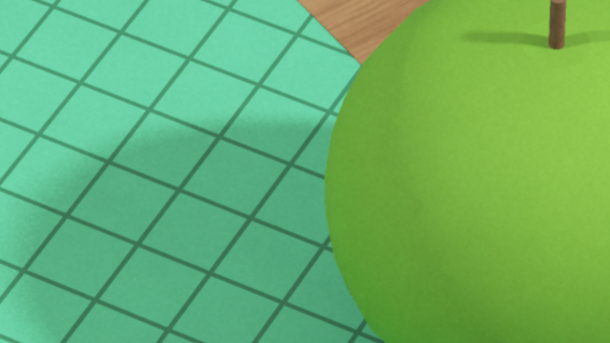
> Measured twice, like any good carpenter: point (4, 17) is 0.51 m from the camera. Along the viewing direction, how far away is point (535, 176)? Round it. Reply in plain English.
The distance from the camera to point (535, 176) is 0.43 m.
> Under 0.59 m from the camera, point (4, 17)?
Yes.
